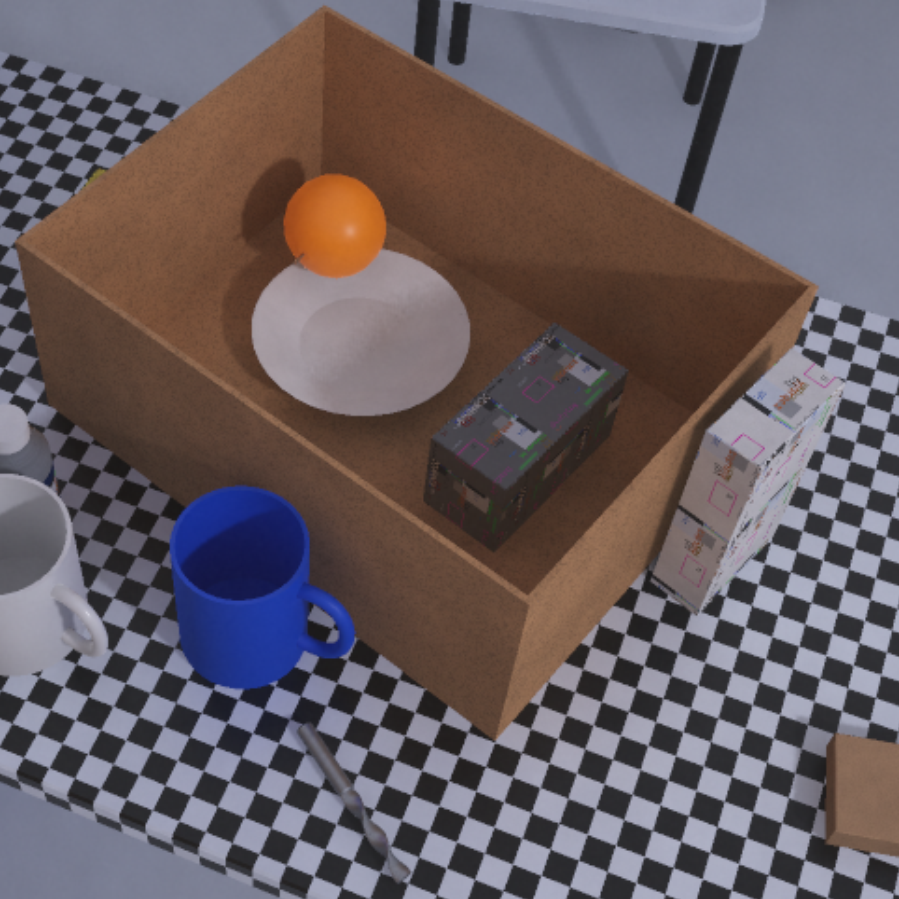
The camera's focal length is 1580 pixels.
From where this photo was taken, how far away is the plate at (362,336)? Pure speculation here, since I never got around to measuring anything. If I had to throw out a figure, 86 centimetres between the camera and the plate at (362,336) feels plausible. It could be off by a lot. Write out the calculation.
Actual size ≈ 15.8 cm
Opposite edges: (254, 350), (468, 320)
Apparent size = √((468 − 254)² + (350 − 320)²) = 216 px
Depth = focal length × actual size / apparent size = 1580 × 15.8 / 216 = 115.6 cm
